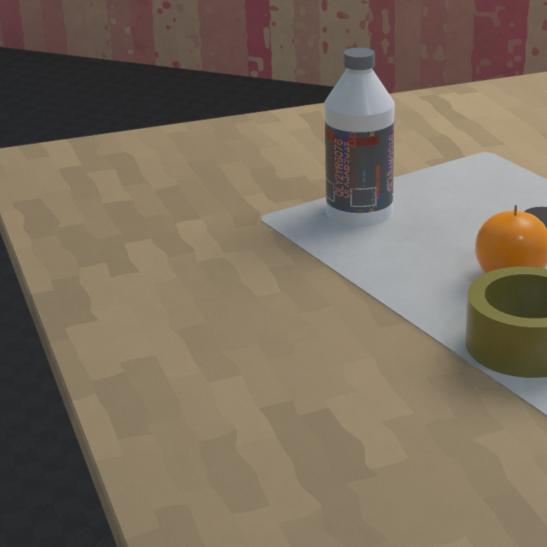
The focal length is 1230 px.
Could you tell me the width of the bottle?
Somewhere near 68 millimetres.

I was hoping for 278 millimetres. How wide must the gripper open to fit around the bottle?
It's about 68 millimetres across.

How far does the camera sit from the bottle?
Somewhere near 1211 millimetres.

